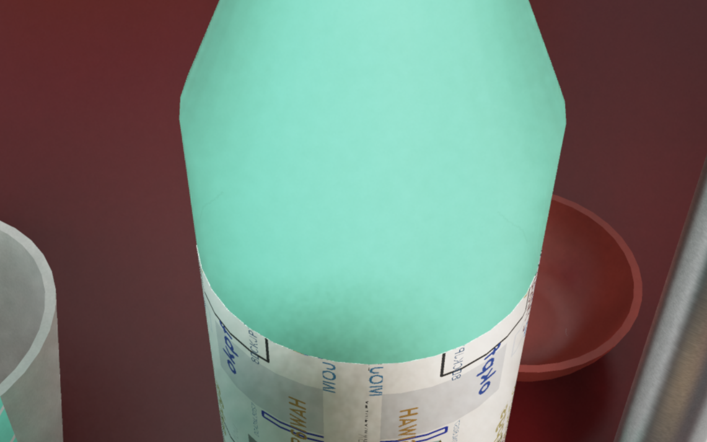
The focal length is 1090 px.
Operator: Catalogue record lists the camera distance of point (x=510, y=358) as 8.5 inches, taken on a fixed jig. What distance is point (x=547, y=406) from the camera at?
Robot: 13.8 inches from the camera.
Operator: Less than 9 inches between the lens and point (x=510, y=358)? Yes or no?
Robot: yes
